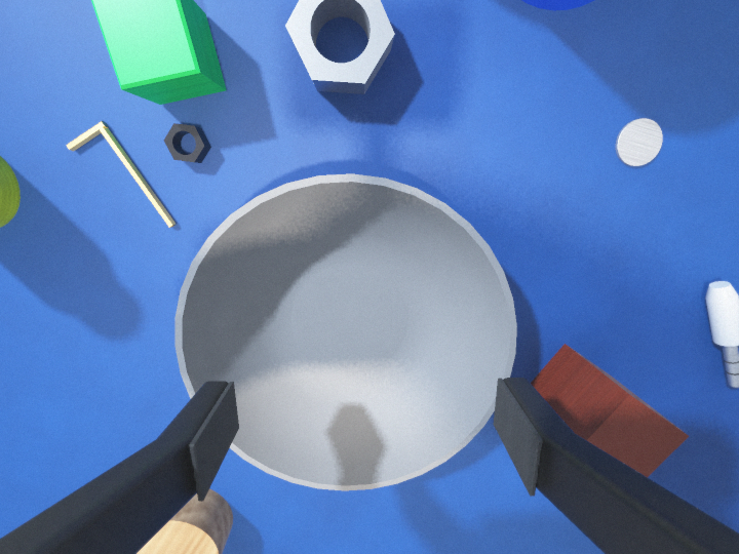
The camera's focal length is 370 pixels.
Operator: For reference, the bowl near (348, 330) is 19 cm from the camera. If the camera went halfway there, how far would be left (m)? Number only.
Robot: 0.095
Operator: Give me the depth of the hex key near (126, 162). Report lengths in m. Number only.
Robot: 0.168
